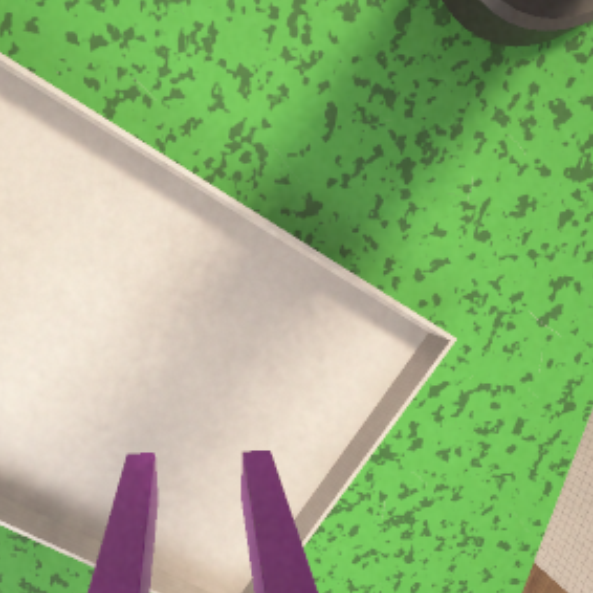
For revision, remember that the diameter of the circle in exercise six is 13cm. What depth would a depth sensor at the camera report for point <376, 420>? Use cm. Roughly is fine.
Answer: ~25cm
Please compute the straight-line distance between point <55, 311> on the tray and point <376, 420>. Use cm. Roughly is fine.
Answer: ~17cm
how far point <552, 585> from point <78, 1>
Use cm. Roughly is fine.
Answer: ~135cm
